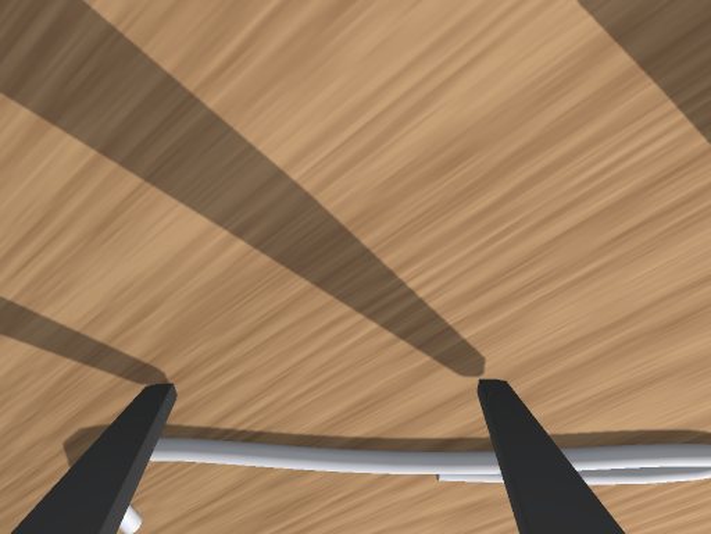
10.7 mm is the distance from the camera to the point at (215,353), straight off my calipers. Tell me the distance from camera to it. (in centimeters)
I think there's been a mix-up: it looks like 10.7 centimeters, not 10.7 mm.

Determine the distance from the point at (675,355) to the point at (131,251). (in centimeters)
Around 13.3 centimeters, point to point.

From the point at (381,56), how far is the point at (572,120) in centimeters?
approx 3.8 centimeters

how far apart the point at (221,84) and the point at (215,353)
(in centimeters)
It comes to 6.4 centimeters.

